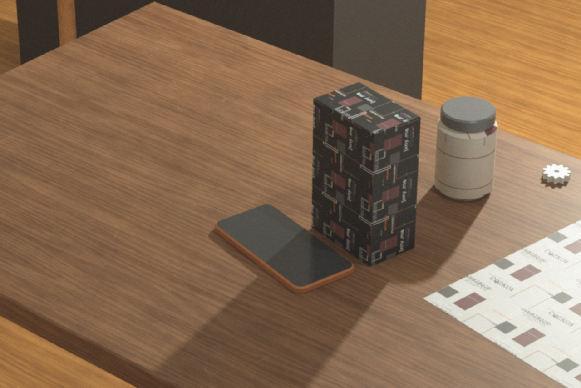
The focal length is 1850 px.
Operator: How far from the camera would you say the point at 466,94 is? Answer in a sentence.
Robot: The z-distance from the camera to the point at 466,94 is 3.59 m.
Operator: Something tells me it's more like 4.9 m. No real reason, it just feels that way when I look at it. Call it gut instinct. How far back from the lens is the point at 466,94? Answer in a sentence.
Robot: Relative to the camera, the point at 466,94 sits at a depth of 3.59 m.
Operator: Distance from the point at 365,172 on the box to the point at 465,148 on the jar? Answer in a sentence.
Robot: Measured in 3D, the distance from the point at 465,148 on the jar to the point at 365,172 on the box is 0.17 m.
